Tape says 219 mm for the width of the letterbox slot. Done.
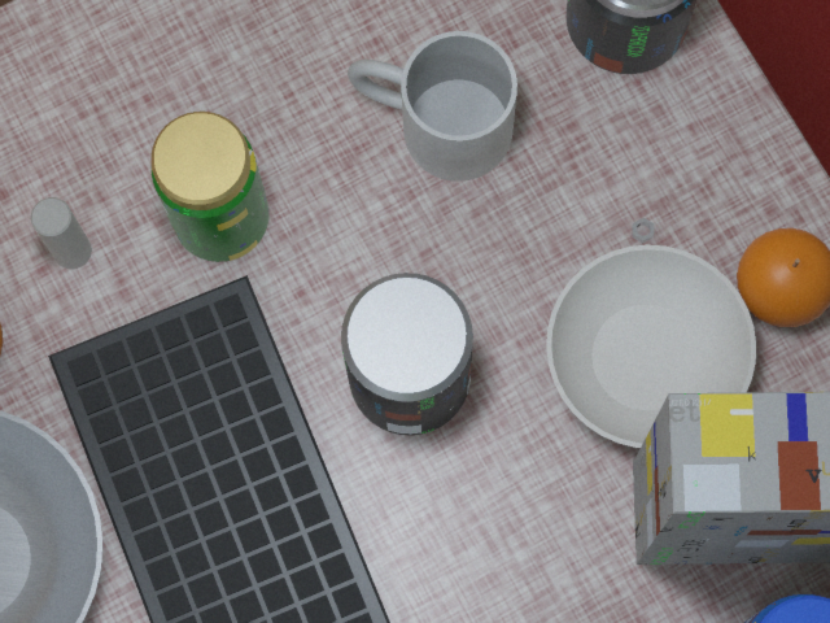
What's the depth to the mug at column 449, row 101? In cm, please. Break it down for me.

Real size ≈ 7.9 cm
Edges: (403, 132), (502, 50)
Apparent size = sqrt((502 - 403)^2 + (132 - 50)^2) = 129 px
Focal length ≈ 2080 px
Depth = focal length * real size / apparent size = 2080 * 7.9 / 129 = 127.4 cm
